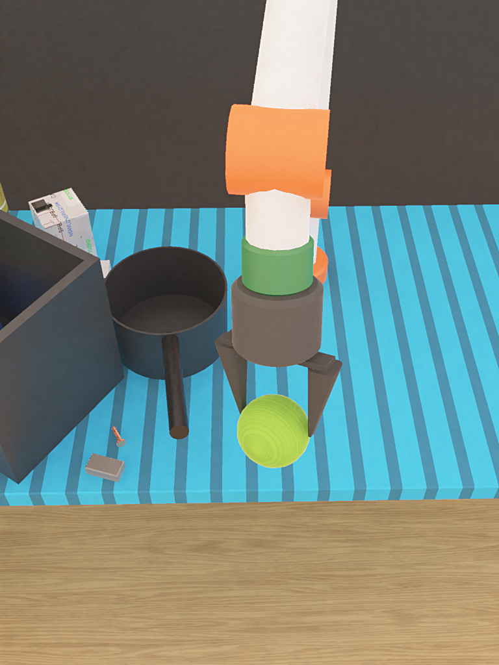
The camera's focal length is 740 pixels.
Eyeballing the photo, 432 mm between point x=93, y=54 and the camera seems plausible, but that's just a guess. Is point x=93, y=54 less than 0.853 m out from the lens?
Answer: no
